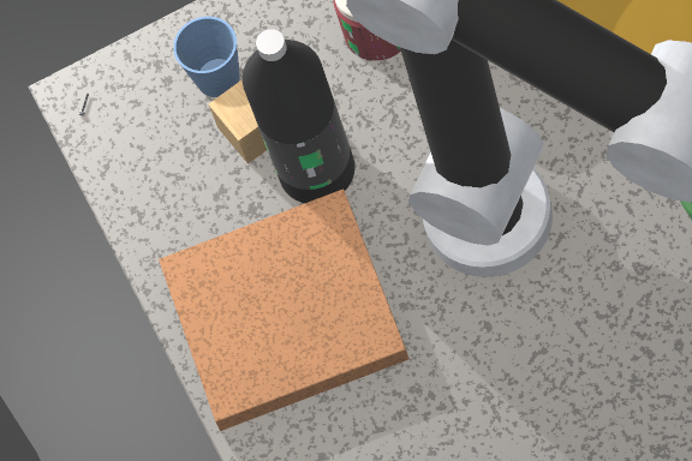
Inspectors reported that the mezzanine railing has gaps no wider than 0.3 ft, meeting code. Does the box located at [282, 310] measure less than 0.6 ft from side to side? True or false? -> false
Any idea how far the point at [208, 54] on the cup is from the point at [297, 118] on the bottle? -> ~1 ft
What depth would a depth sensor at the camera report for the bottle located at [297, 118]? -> I'd say 11.9 ft.
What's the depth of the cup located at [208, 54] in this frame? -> The camera is 12.8 ft from the cup located at [208, 54].
